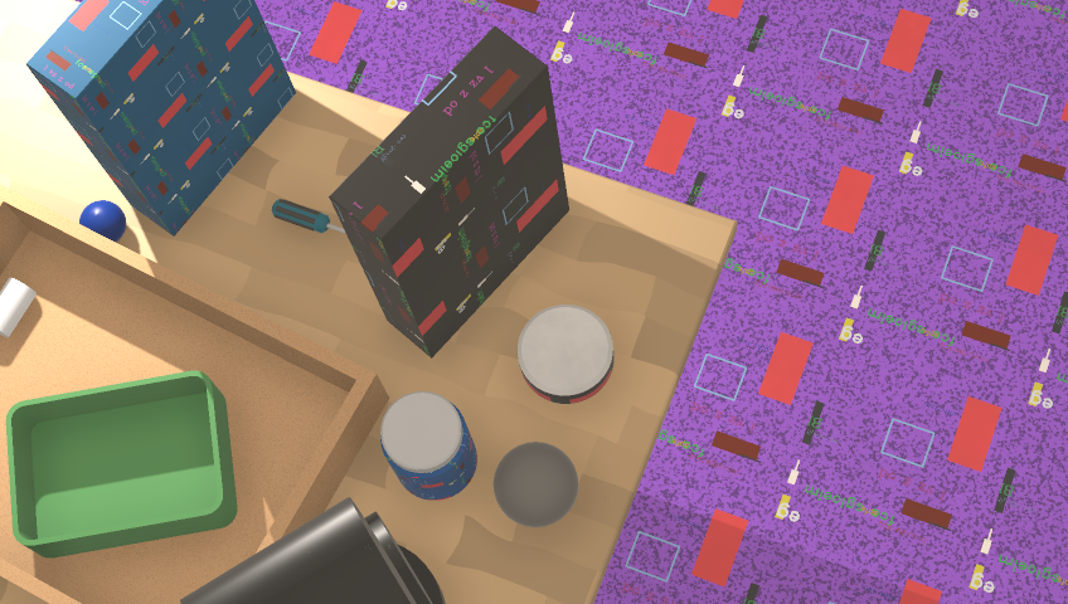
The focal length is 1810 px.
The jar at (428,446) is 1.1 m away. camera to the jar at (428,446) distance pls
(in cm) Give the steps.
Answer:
Depth ≈ 110.0 cm, as given
Answer: 110.0 cm
